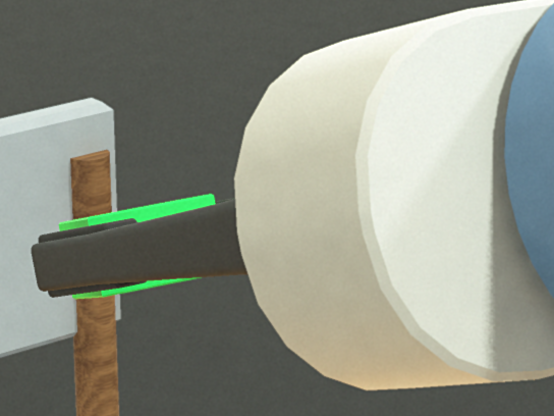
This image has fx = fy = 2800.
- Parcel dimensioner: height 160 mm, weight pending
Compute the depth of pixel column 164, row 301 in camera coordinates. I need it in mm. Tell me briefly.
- Estimated at 3769 mm.
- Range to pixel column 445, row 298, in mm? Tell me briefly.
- About 408 mm from the camera.
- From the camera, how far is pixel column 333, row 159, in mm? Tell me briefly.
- Looks like 408 mm.
